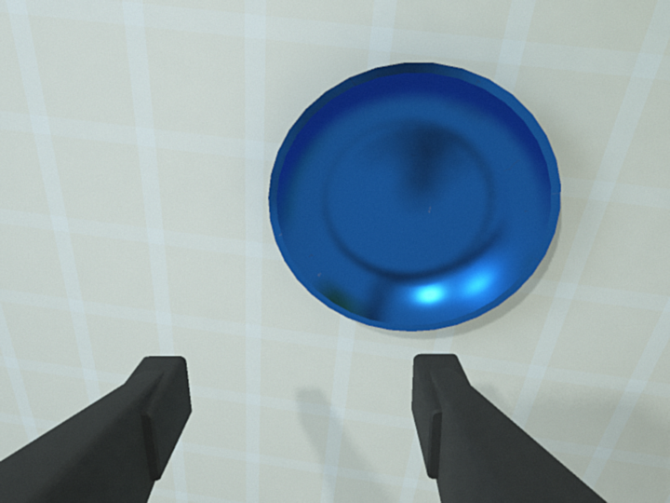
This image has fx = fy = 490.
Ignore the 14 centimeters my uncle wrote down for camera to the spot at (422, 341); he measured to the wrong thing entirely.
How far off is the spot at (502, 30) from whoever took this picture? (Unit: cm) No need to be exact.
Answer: 15
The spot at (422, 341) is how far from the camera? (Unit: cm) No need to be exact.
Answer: 21
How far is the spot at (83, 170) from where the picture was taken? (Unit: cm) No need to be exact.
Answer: 19
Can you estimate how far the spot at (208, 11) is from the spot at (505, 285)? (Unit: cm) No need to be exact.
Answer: 14
